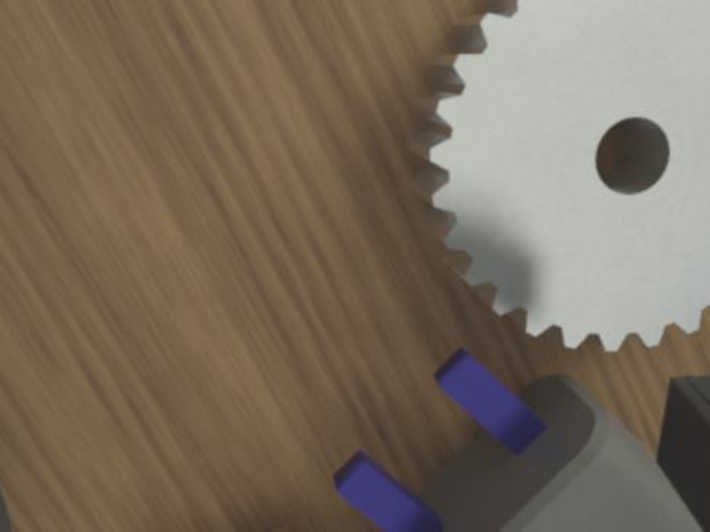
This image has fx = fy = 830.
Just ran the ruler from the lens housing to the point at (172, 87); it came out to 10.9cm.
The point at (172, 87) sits 10.9cm from the camera.
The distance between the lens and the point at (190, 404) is 12cm.
